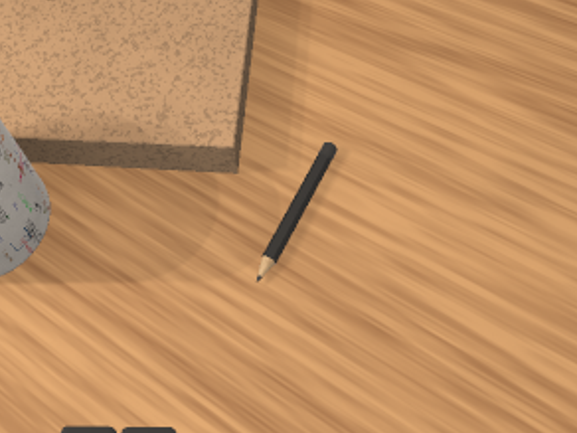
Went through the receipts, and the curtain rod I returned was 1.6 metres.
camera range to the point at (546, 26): 0.406 metres
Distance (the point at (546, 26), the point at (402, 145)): 0.111 metres
